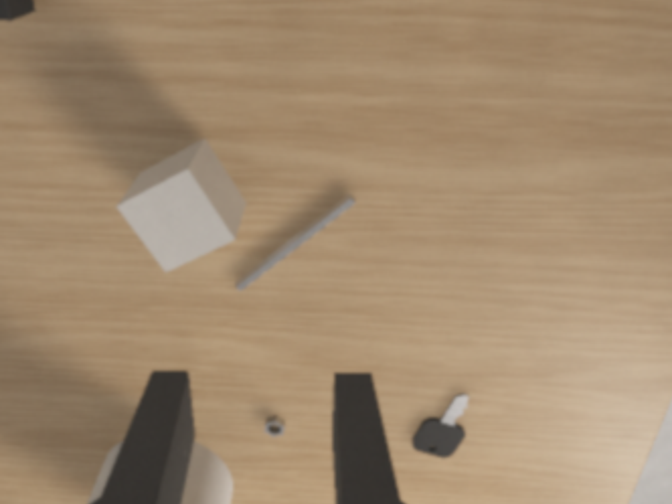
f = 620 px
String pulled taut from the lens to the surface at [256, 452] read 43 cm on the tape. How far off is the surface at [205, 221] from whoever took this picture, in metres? Measured from the camera, the surface at [205, 221] is 0.293 m away.
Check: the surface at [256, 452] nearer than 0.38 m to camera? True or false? false
